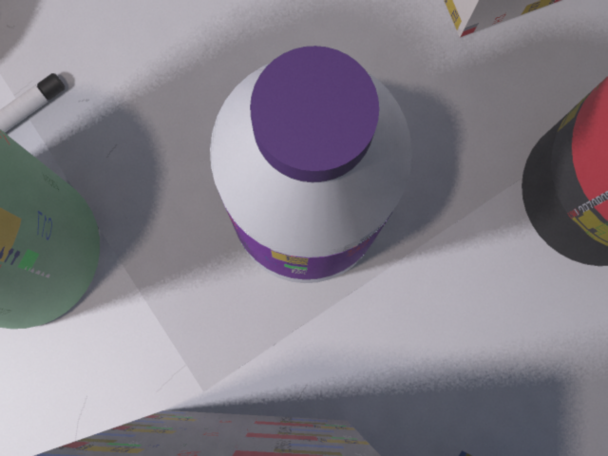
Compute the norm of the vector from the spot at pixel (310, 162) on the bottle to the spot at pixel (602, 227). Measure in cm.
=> The 3D distance between the spot at pixel (310, 162) on the bottle and the spot at pixel (602, 227) comes to 12.7 centimeters.
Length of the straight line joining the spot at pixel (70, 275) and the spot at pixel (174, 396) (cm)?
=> Straight-line distance, the spot at pixel (70, 275) to the spot at pixel (174, 396): 6.3 centimeters.
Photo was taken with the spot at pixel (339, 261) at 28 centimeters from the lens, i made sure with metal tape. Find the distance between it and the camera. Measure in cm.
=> The distance between the lens and the spot at pixel (339, 261) is 28 centimeters.
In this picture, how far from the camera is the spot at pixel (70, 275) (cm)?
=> The spot at pixel (70, 275) sits 30 centimeters from the camera.
